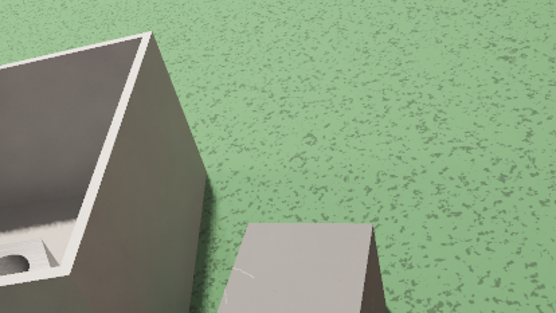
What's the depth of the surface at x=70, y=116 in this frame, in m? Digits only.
0.26

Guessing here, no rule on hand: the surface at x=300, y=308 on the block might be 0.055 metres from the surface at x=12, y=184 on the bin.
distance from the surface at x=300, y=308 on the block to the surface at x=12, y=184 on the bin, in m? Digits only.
0.187

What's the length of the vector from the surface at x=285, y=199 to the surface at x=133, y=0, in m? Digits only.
0.31

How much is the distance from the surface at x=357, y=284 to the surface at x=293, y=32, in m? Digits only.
0.249

